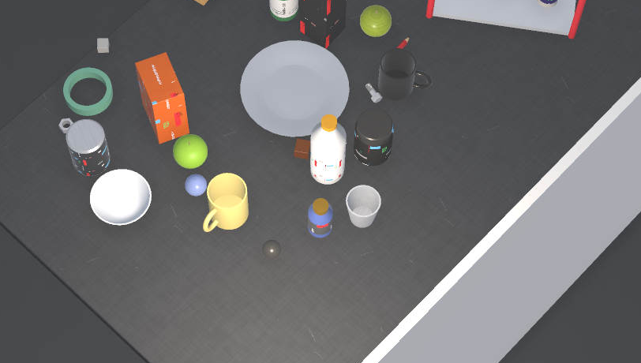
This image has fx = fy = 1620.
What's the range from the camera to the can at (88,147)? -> ~3.08m
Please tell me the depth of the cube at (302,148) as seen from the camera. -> ~3.18m
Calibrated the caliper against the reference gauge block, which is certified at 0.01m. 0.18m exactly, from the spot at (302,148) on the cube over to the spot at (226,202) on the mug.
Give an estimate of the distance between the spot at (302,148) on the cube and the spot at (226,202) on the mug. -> 0.18m
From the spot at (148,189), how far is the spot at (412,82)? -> ~0.56m
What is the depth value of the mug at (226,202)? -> ~3.1m
